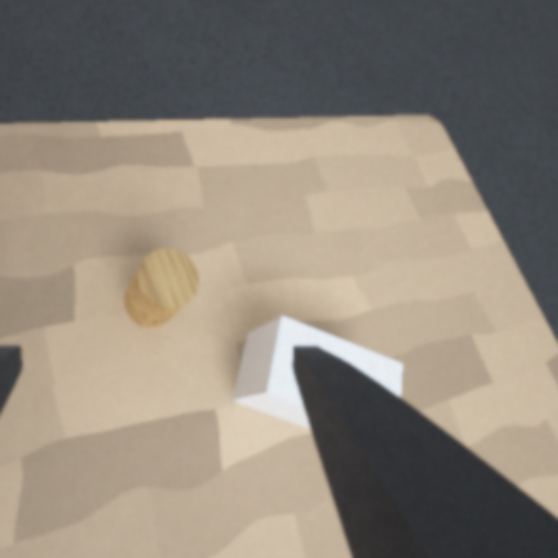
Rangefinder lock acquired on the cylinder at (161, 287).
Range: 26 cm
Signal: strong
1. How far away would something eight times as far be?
Going by the figure you gave, it's 208 cm.
